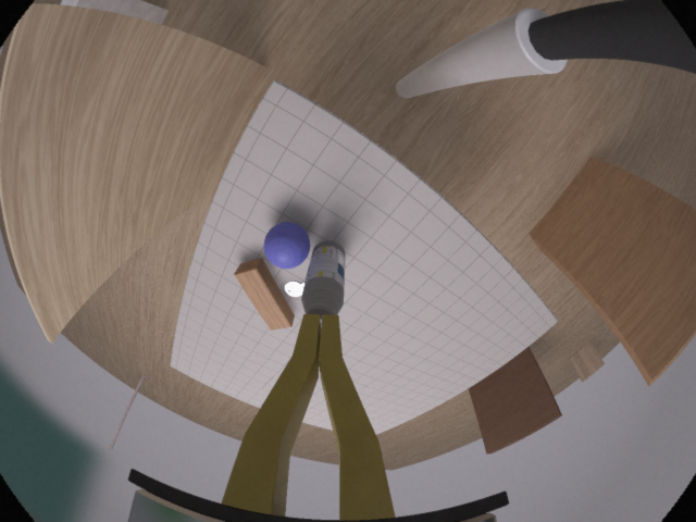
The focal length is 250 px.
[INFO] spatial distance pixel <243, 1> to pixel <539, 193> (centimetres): 177
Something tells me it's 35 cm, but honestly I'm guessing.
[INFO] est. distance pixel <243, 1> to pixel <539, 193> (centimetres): 177
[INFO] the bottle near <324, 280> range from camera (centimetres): 26
